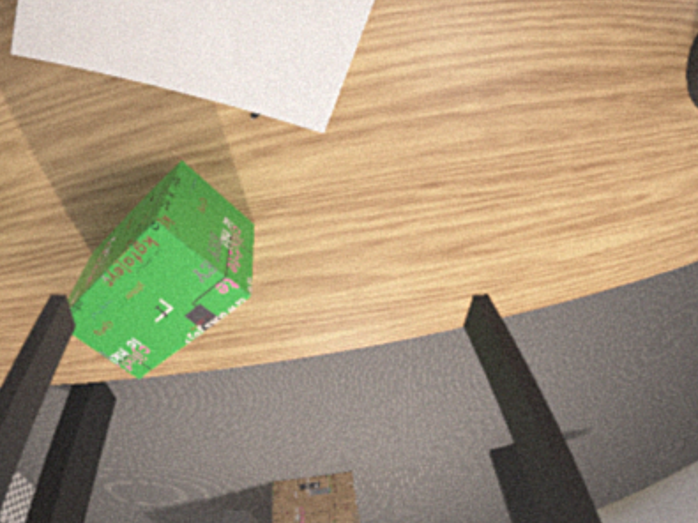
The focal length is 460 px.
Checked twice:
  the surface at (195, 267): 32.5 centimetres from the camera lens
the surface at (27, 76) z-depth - 31.2 centimetres.
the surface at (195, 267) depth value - 32.5 centimetres.
